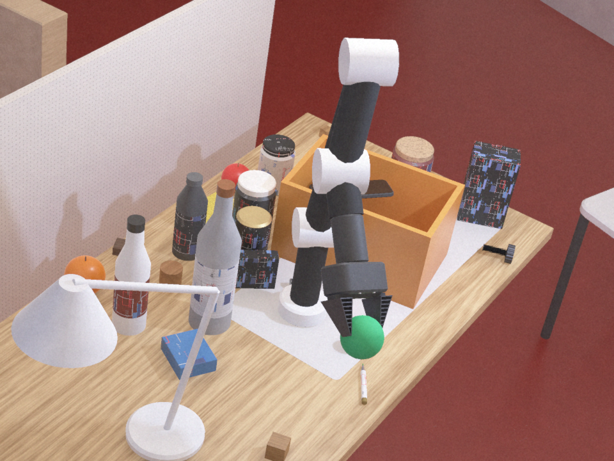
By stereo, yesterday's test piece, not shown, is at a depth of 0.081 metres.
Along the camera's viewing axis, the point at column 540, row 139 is 4.44 metres out.
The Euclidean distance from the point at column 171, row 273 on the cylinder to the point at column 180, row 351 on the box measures 0.2 metres.
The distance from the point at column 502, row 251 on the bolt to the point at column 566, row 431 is 0.94 metres.
